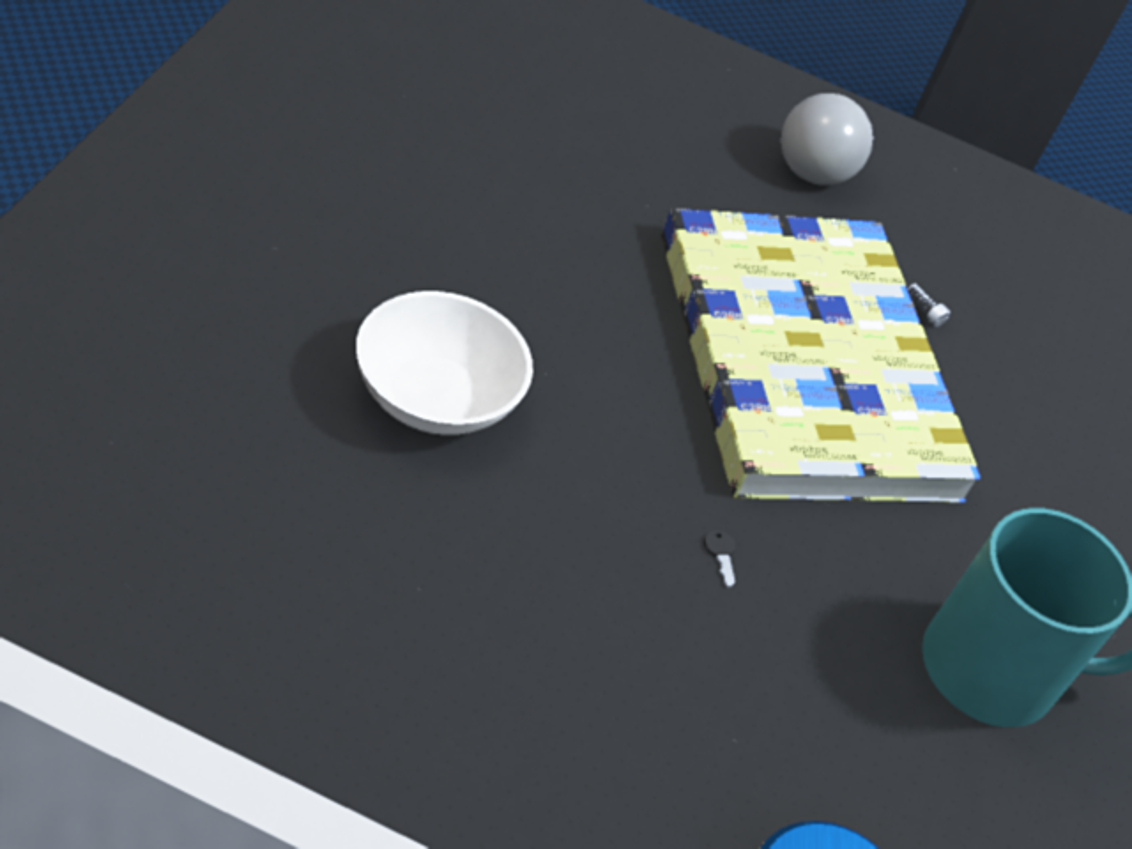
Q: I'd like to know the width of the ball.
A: Probably around 6.4 cm.
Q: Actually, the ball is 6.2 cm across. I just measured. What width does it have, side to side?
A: 6.2 cm wide.
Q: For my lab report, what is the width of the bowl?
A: 10.1 cm wide.
